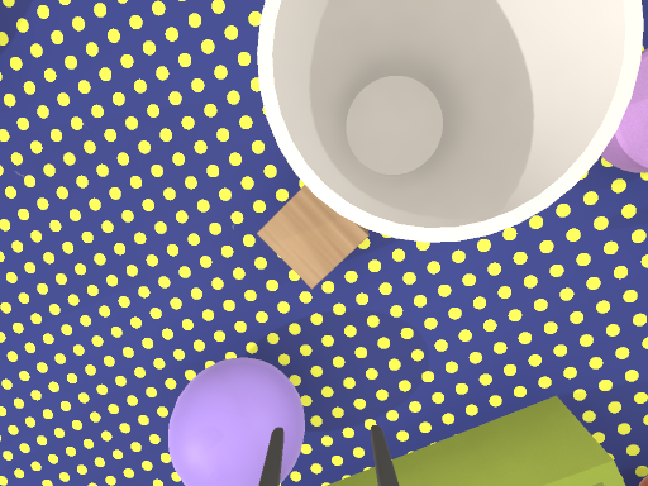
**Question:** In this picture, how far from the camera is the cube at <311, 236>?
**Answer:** ~16.4 cm

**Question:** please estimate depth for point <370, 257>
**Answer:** ~19.7 cm

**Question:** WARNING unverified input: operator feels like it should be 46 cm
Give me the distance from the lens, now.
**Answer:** ~19.7 cm

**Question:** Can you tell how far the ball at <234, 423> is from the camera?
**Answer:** ~15.7 cm

